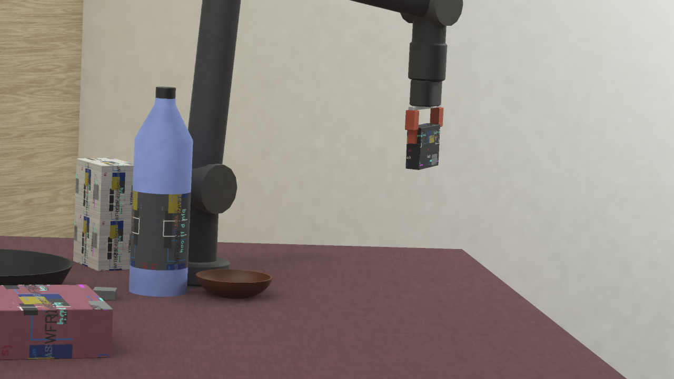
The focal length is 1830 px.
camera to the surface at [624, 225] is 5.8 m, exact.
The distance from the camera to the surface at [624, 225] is 5.8 m.
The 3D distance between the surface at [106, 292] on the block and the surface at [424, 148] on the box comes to 0.88 m.
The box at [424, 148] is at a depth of 3.7 m.
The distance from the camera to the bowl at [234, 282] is 3.11 m.
